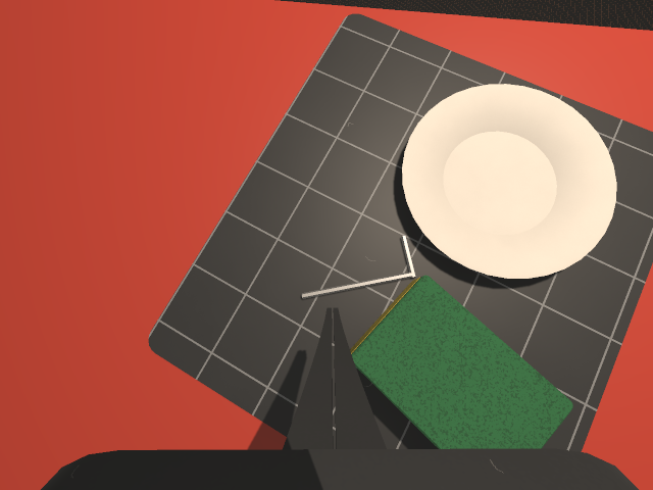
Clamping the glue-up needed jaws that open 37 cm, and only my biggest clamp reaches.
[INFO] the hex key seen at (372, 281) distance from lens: 22.1 cm
